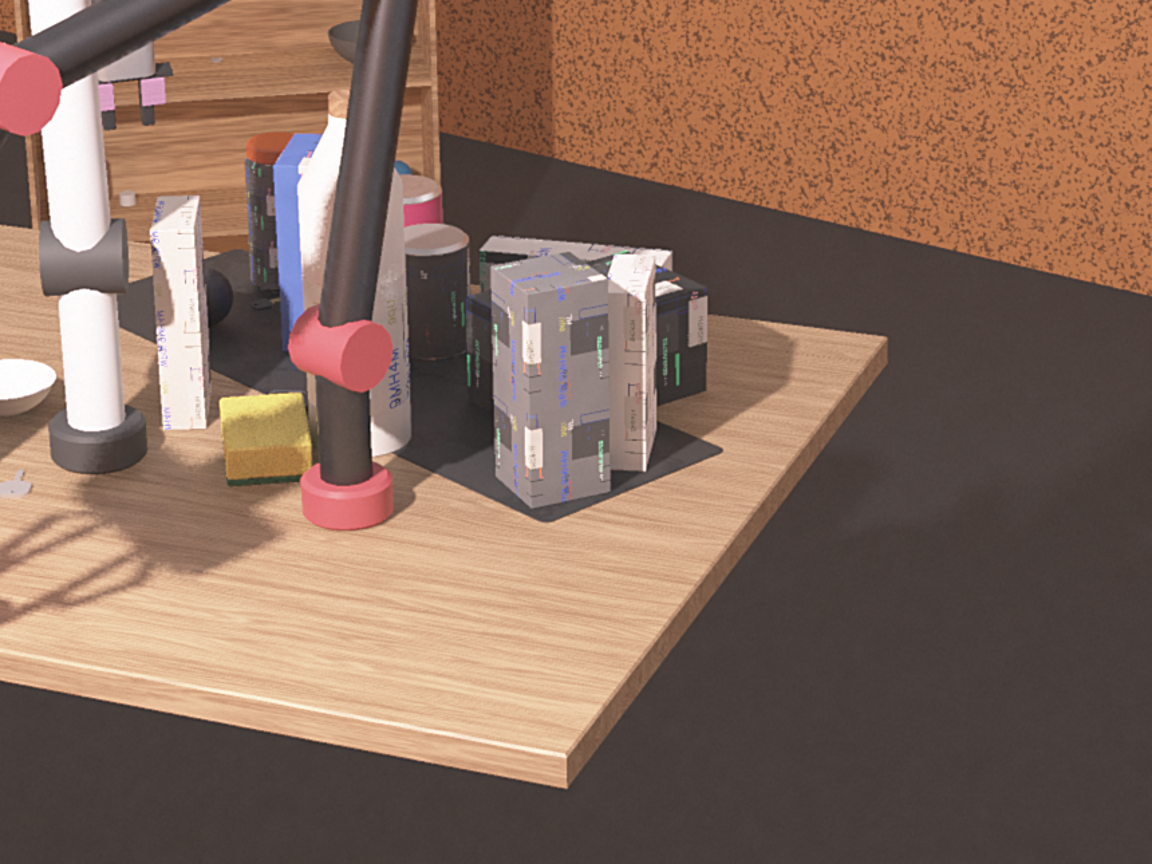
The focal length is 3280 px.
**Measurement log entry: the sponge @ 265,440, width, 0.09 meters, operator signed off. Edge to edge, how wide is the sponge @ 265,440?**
0.09 meters

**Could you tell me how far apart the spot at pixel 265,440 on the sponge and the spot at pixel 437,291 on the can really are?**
About 0.35 meters

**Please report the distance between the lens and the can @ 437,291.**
About 3.69 meters

